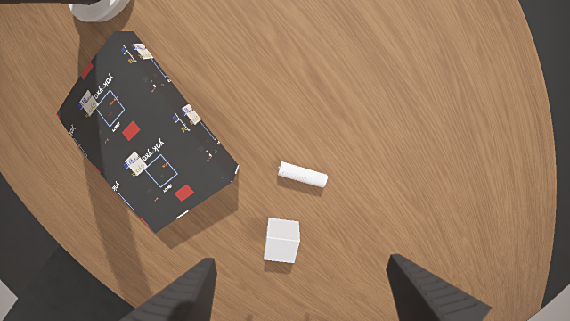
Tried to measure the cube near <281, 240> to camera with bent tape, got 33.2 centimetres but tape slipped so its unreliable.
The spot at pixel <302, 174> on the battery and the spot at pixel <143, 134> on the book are 16 centimetres apart.
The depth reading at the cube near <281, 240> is 27 centimetres.
